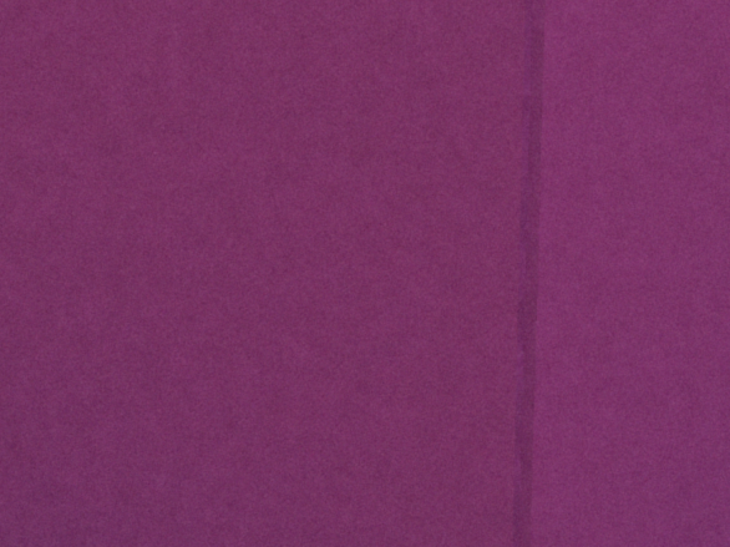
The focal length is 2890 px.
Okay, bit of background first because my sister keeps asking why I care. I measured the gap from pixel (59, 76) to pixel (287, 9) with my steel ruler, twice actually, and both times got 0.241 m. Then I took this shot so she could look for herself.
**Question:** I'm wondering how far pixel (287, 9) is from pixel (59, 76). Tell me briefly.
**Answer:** Measured point to point, pixel (59, 76) and pixel (287, 9) are 0.241 m apart.

